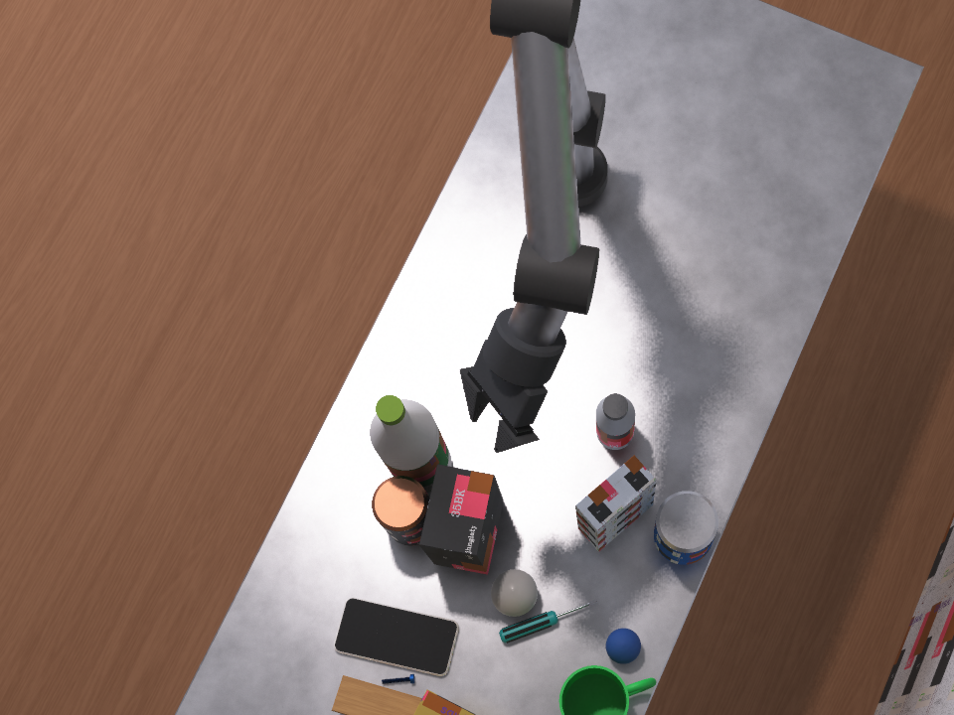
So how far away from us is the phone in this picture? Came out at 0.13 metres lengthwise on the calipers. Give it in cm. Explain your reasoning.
Real size = 13.0 cm (given)
Edges: (339, 623), (453, 649)
Size in the image = √((453 − 339)² + (649 − 623)²) = 117 px
Focal length ≈ 1590 px
Depth = focal length × real size / size in the image = 1590 × 13.0 / 117 = 176.7 cm
